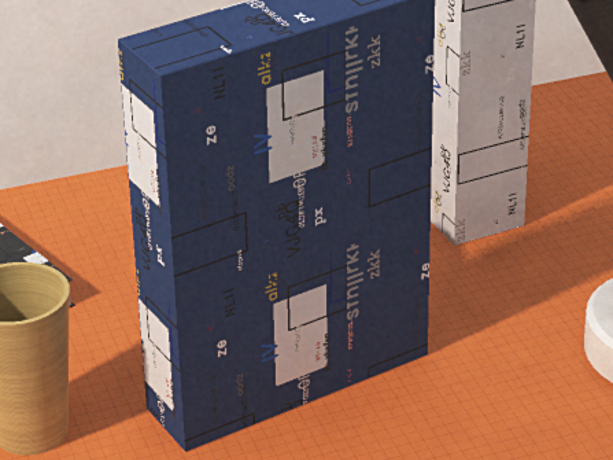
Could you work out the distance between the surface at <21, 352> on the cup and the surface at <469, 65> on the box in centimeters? About 38.8cm
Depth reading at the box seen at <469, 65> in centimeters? About 139.1cm
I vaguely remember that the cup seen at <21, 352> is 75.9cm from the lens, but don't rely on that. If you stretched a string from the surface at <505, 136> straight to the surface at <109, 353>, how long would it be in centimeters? About 32.9cm
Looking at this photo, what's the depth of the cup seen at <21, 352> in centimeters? About 122.2cm
